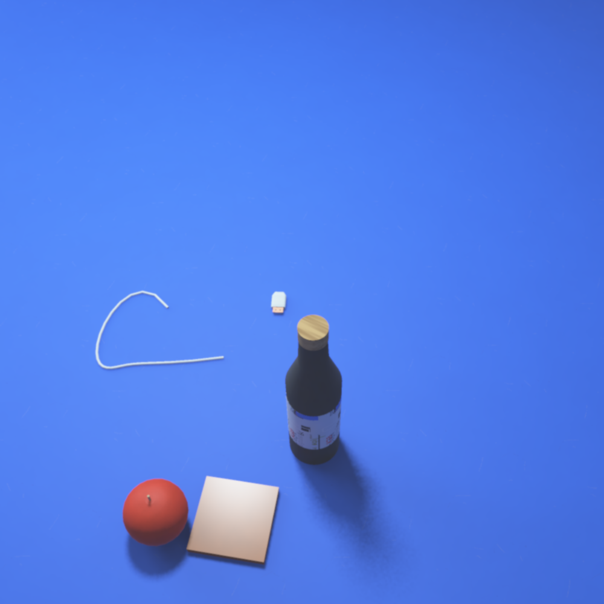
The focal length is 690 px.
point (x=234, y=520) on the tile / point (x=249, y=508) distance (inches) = 0.8
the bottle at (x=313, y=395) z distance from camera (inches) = 27.3
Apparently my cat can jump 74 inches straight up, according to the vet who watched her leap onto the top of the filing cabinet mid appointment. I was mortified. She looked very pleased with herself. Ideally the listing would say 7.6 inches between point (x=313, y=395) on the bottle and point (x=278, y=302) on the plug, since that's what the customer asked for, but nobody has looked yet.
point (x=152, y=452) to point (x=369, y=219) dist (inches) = 19
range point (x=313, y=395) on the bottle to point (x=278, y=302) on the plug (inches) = 11
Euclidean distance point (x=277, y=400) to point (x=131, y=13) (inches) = 39.7
